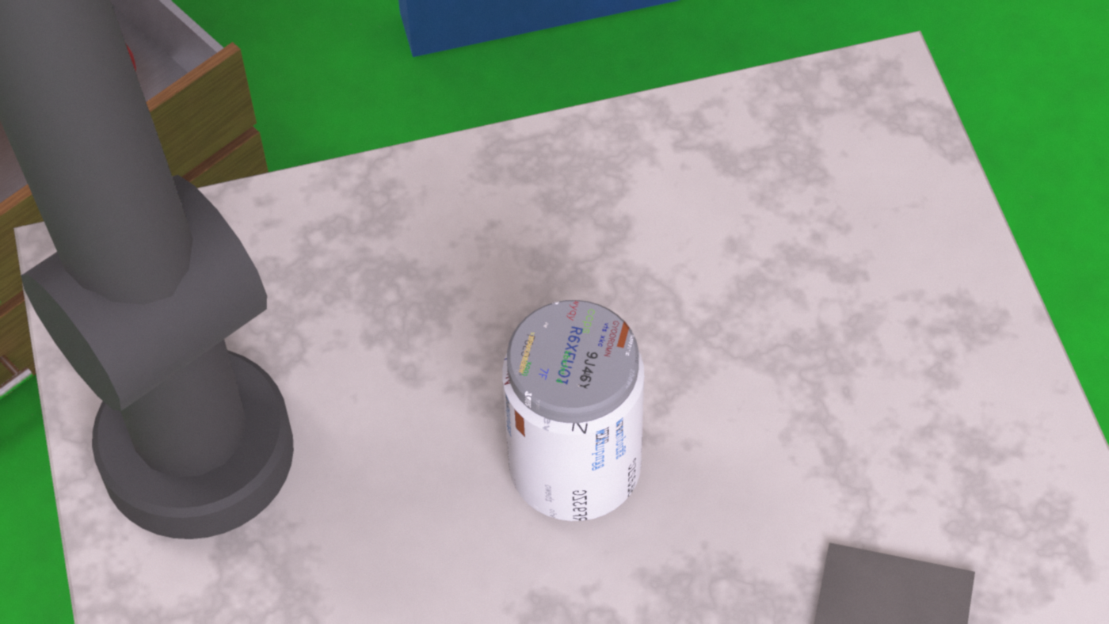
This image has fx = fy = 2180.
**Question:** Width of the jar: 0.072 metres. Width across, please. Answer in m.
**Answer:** 0.072 metres

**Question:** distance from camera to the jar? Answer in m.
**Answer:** 1.109 metres

